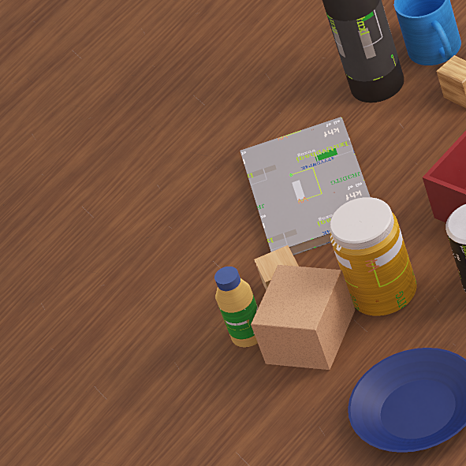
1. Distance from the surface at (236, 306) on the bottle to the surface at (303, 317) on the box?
~0.09 meters
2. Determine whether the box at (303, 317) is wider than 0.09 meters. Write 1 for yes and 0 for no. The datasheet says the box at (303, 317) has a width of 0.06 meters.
0
